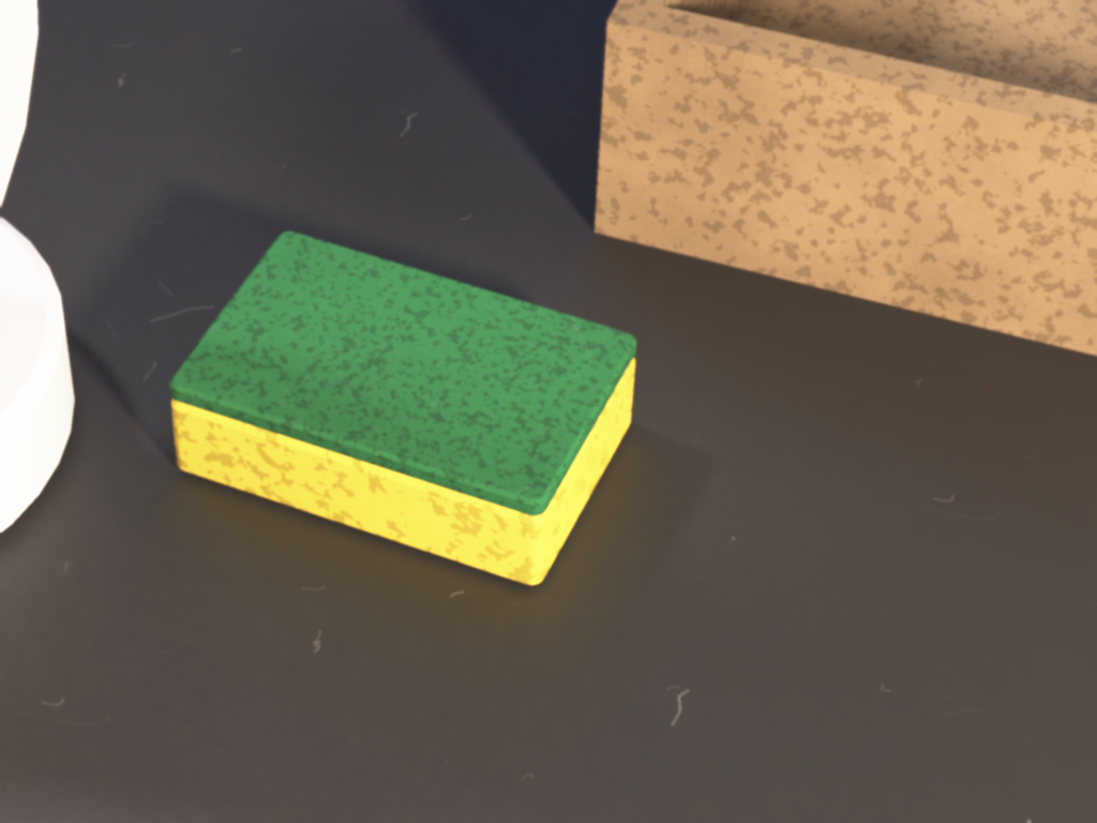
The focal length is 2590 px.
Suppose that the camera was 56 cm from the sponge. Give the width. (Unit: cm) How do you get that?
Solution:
Distance from the camera ≈ 56.0 cm, as given
Opposite edges: (357, 527), (441, 276)
Span in the image = √((441 − 357)² + (527 − 276)²) = 265 px
True span = distance from the camera × span in the image ÷ focal length = 56.0 × 265 ÷ 2590 = 5.7 cm
